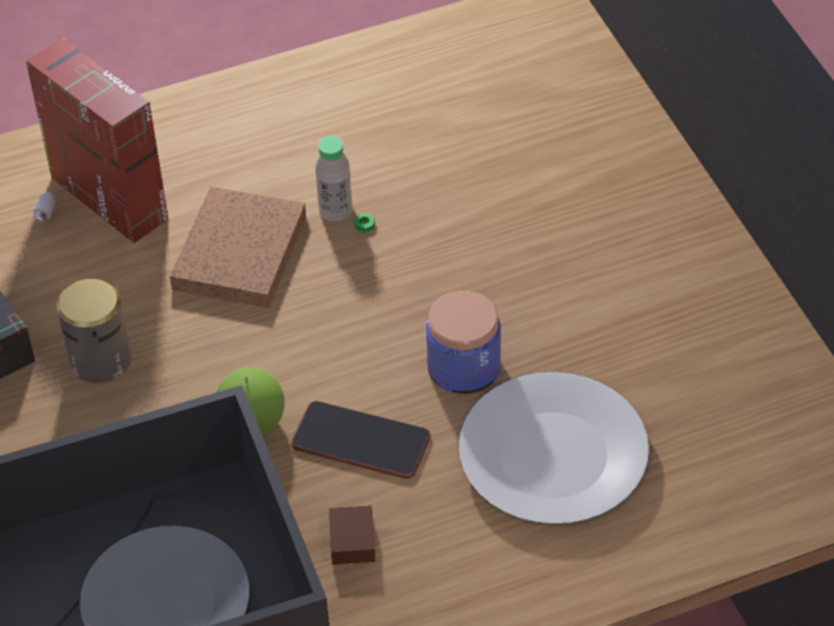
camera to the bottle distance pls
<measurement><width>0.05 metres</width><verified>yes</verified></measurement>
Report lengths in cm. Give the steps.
Actual span ≈ 5.0 cm (from the question)
Opposite edges: (315, 179), (349, 177)
Apparent span = sqrt((349 - 315)^2 + (179 - 177)^2) = 34 px
Focal length ≈ 2220 px
Distance from the camera = focal length * actual span / apparent span = 2220 * 5.0 / 34 = 326.5 cm
